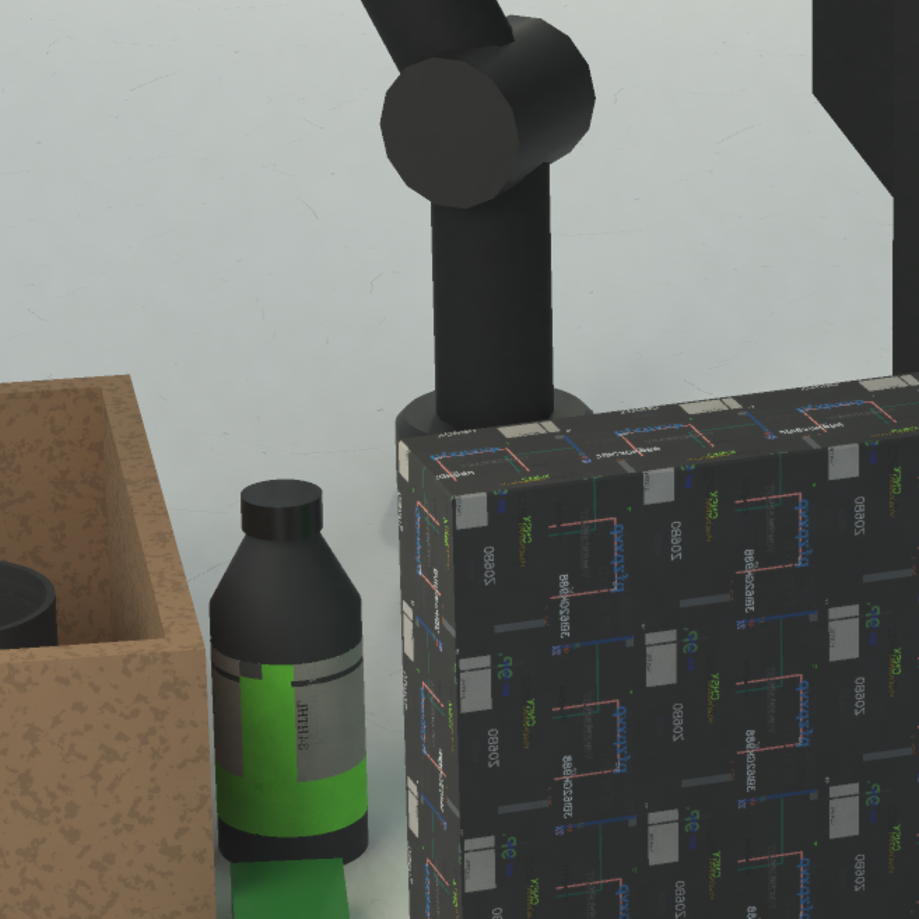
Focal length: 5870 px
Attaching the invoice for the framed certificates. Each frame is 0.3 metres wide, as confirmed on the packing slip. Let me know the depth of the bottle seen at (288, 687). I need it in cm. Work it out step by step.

True size ≈ 14.0 cm
Edge pixels: (281, 480), (293, 859)
Size in the image = √((293 − 281)² + (859 − 480)²) = 379 px
Depth = focal length × true size ÷ size in the image = 5870 × 14.0 ÷ 379 = 216.8 cm
